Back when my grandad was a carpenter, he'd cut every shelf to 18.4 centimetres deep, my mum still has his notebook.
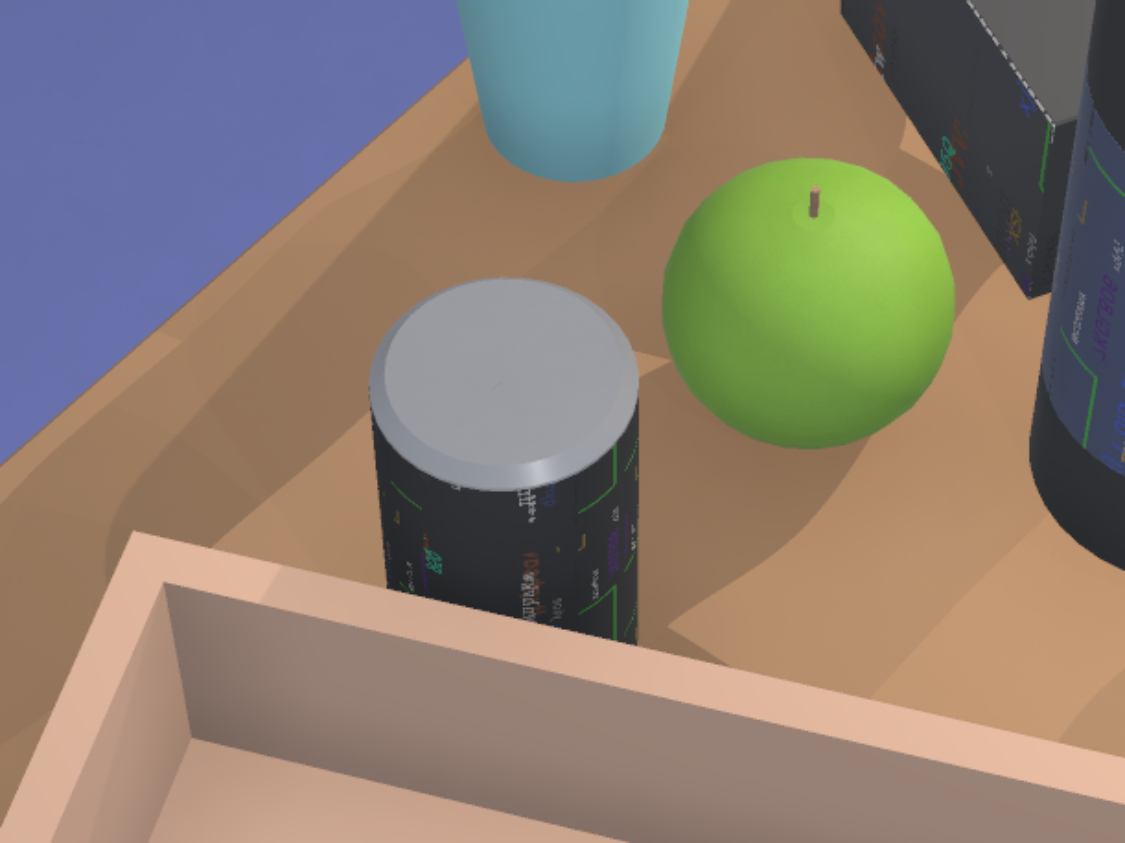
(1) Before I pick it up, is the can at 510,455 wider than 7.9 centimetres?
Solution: no
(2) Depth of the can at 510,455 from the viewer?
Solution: 83.4 centimetres
